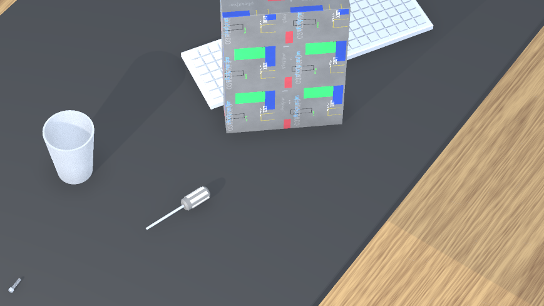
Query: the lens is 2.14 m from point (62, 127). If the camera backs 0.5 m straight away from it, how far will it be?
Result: 2.64 m
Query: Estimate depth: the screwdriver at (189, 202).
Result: About 2.12 m
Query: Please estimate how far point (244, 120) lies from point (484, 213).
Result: About 0.84 m
